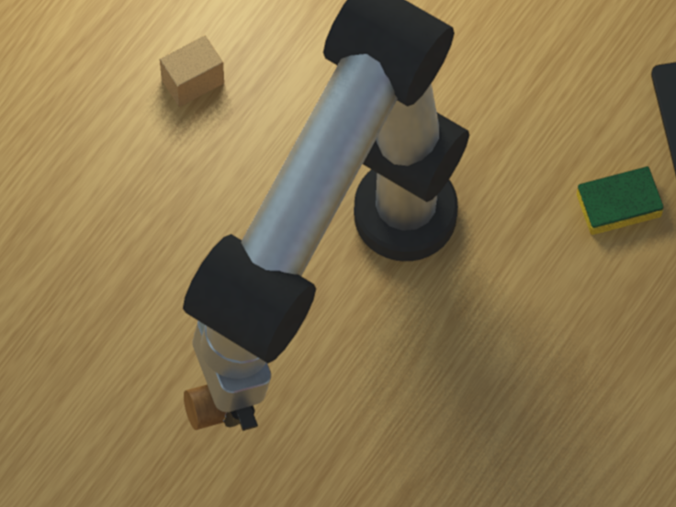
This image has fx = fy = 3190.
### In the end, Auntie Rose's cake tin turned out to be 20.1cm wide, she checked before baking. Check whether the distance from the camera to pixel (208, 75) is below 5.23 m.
Yep.

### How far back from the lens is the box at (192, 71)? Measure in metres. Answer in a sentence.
The distance between the lens and the box at (192, 71) is 3.65 m.

